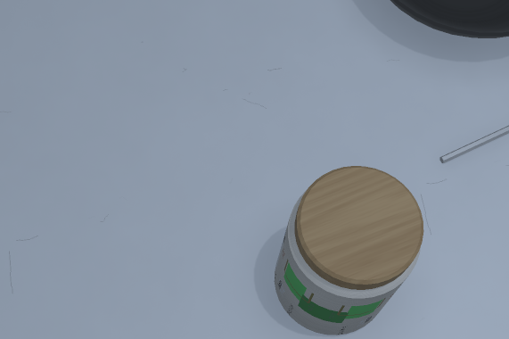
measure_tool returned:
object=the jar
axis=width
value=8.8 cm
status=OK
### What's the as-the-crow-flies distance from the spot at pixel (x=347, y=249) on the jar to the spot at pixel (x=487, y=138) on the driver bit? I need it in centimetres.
24.5 cm

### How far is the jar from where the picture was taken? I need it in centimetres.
54.9 cm

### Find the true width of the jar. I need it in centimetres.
8.8 cm

